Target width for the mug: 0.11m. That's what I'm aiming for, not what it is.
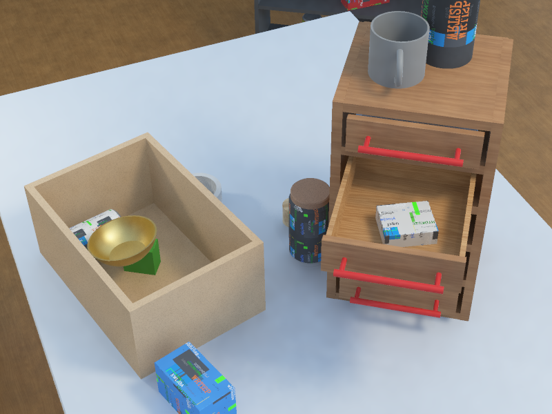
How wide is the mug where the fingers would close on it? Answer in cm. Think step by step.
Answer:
Distance from the camera ≈ 150.3 cm
Edge pixels: (369, 47), (426, 52)
Apparent size = √((426 - 369)² + (52 - 47)²) = 57 px
Focal length ≈ 990 px
Physical size = distance from the camera · apparent size / focal length = 150.3 · 57 / 990 = 8.7 cm
